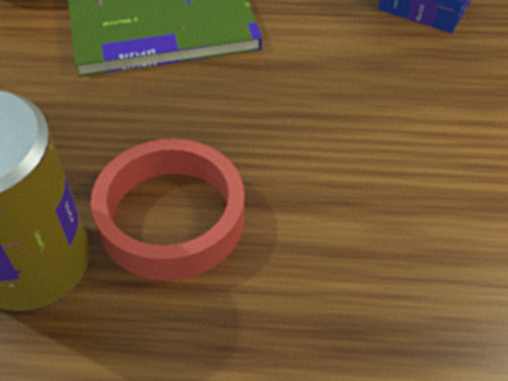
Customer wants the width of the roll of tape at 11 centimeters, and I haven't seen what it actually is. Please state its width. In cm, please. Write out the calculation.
Distance from the camera: about 39.2 cm
Edges: (92, 209), (243, 209)
Apparent span = 243 - 92 = 151 px
Focal length: about 640 px
Real span = distance from the camera * apparent span / focal length = 39.2 * 151 / 640 = 9.2 cm
